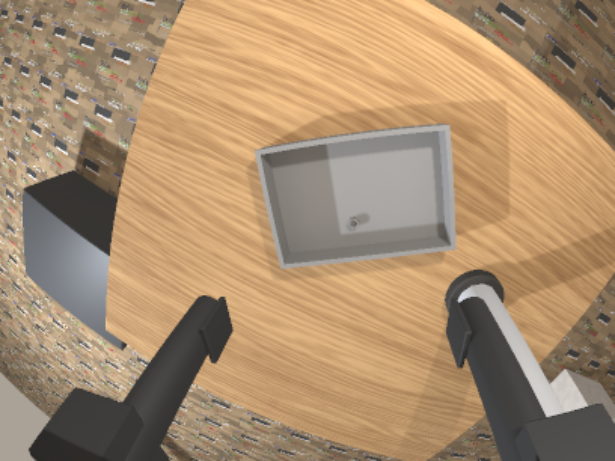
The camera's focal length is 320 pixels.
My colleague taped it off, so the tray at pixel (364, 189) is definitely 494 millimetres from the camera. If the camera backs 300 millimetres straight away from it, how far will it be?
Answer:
794 millimetres
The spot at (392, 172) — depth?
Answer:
~477 millimetres
